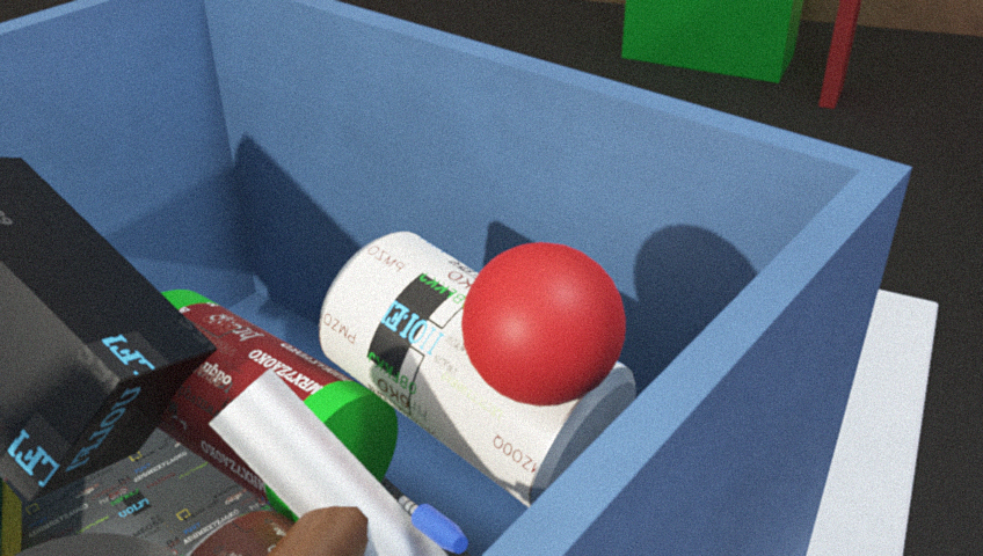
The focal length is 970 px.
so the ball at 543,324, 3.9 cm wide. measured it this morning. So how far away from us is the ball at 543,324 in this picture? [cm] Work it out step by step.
Real size: about 3.9 cm (given)
Opposite edges: (485, 382), (601, 266)
Size in the image = sqrt((601 - 485)^2 + (382 - 266)^2) = 164 px
Depth = focal length * real size / size in the image = 970 * 3.9 / 164 = 23.1 cm
